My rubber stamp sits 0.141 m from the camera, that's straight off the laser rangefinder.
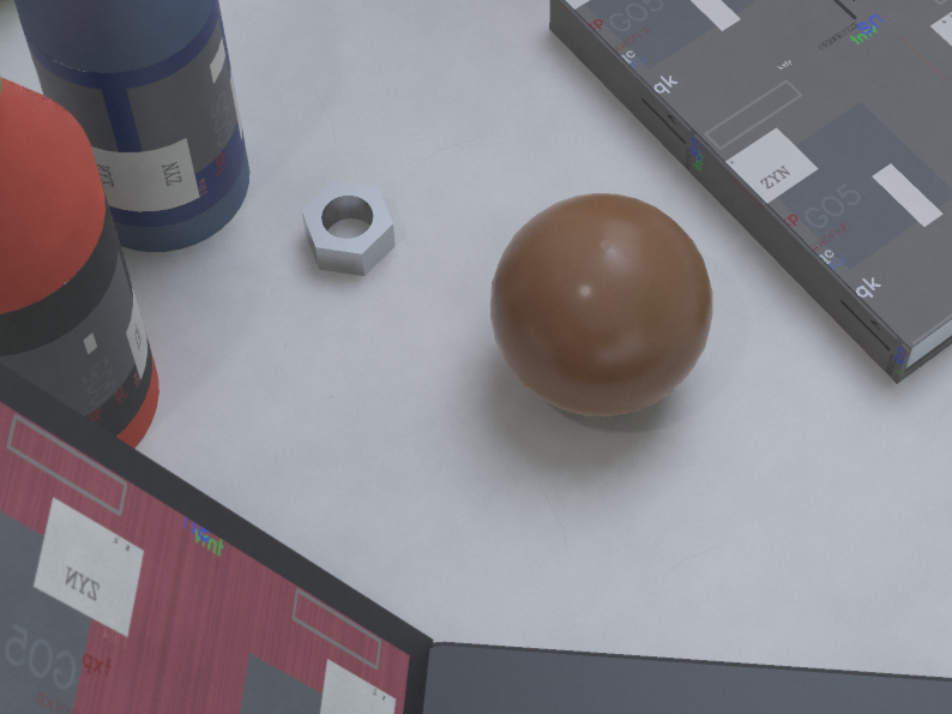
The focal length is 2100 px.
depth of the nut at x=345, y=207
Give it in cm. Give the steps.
True size ≈ 2.6 cm
Edges: (310, 243), (387, 213)
Size in pixels = √((387 - 310)² + (243 - 213)²) = 83 px
Distance from the camera = focal length · true size / size in pixels = 2100 · 2.6 / 83 = 65.8 cm
